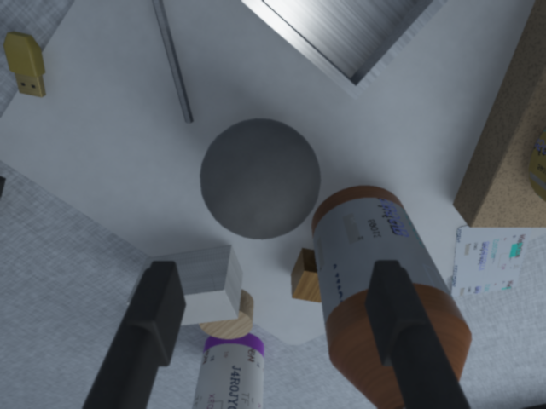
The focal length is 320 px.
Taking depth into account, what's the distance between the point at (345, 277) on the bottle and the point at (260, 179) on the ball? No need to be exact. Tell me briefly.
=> Approximately 7 centimeters.
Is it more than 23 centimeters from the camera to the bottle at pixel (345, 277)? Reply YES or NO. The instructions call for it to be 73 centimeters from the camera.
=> NO.
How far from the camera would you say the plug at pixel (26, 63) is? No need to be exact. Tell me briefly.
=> 17 centimeters.
